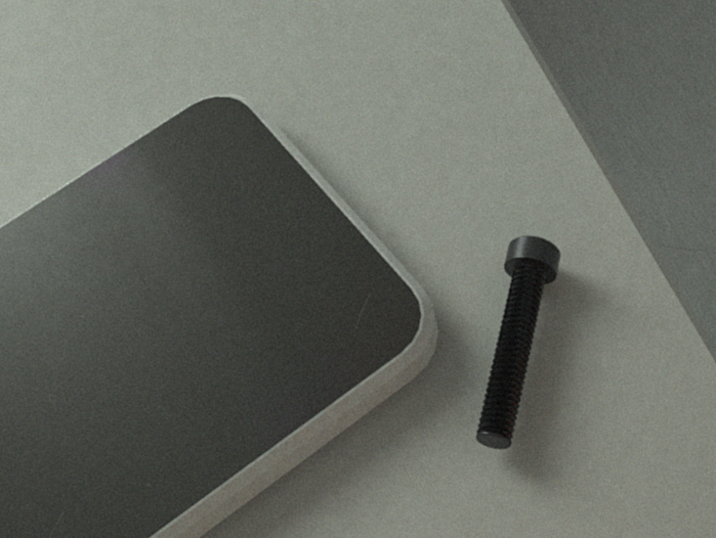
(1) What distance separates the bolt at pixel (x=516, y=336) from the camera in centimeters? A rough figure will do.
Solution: 19 cm
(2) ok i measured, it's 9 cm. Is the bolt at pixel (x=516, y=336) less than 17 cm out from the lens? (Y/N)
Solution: Y
